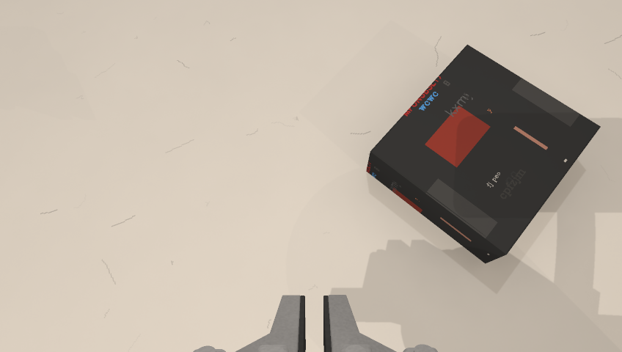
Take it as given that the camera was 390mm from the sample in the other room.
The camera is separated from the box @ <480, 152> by 208mm.
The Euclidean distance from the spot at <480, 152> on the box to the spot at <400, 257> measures 69mm.
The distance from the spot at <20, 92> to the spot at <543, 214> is 336mm.
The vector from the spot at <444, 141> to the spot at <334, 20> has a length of 125mm.
